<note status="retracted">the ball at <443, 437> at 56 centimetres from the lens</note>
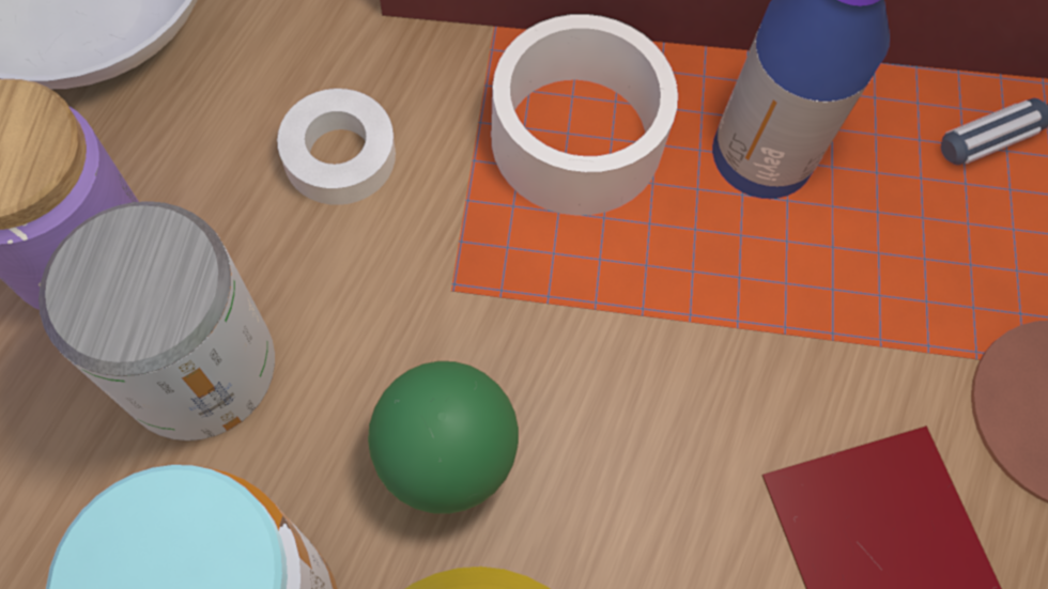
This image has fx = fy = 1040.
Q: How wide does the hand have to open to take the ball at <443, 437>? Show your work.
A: Distance from the camera ≈ 44.7 cm
Edge pixels: (390, 491), (497, 384)
Size in the image = sqrt((497 - 390)^2 + (491 - 384)^2) = 151 px
Actual size = distance from the camera * size in the image / focal length = 44.7 * 151 / 1040 = 6.5 cm
